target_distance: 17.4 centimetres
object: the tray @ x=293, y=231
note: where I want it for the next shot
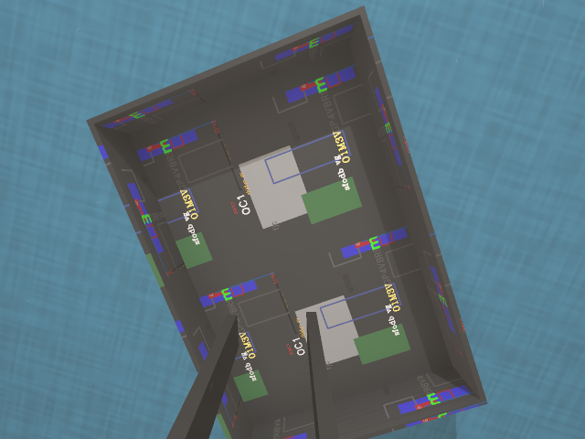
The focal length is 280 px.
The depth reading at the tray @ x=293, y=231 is 23.4 centimetres.
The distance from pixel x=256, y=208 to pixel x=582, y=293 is 28.1 centimetres.
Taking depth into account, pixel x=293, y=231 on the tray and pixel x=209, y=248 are 7.2 centimetres apart.
